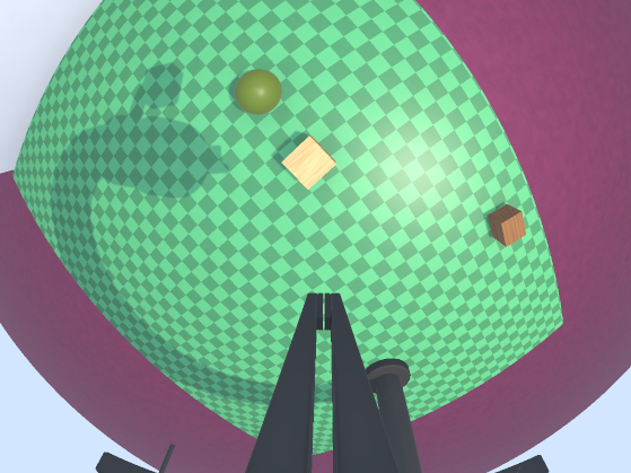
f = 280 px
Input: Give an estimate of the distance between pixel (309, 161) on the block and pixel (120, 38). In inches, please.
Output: 15 inches
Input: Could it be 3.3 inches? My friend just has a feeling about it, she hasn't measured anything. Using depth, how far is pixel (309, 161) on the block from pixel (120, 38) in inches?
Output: 15 inches
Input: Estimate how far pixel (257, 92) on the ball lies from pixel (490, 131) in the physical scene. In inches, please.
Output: 12.3 inches
